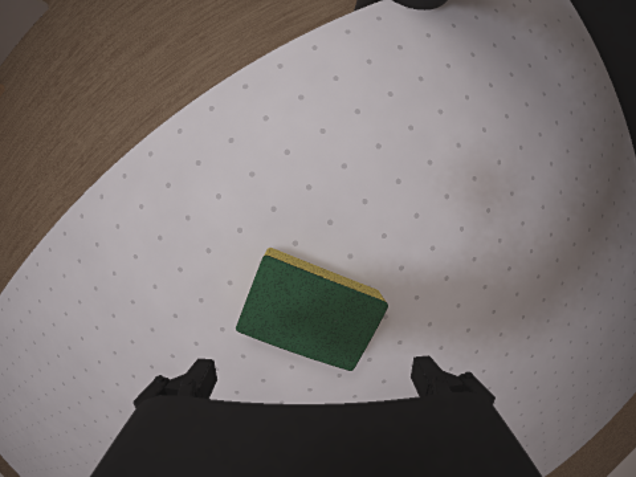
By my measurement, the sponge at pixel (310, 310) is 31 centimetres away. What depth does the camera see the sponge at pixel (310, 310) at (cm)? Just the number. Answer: 31
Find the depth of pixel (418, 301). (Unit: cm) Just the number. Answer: 36.3
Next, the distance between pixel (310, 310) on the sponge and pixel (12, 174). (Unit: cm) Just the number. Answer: 195.3
